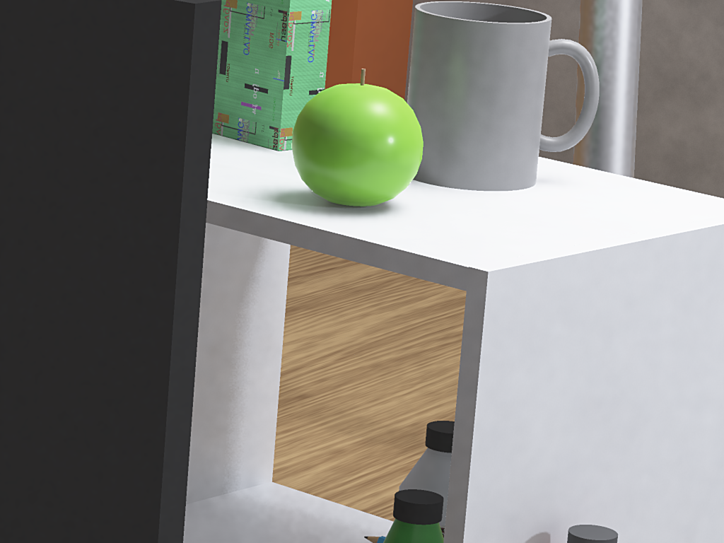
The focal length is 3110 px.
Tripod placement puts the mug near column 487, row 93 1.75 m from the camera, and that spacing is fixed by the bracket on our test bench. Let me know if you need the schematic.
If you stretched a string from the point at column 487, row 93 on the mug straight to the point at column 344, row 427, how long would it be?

Approximately 0.54 m.

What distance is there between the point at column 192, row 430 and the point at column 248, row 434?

Approximately 0.06 m.

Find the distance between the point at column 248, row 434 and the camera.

Approximately 2.02 m.

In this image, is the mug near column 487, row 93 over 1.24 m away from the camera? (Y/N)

Y.

